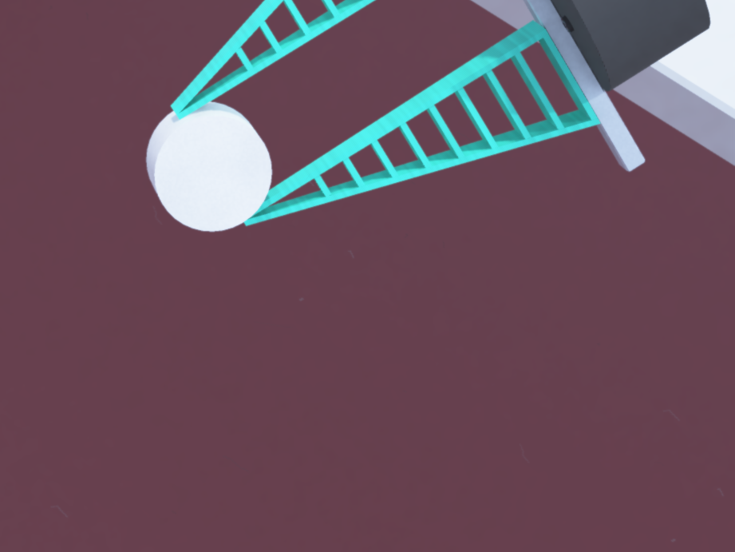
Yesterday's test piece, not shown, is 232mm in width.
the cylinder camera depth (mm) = 879
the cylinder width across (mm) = 32
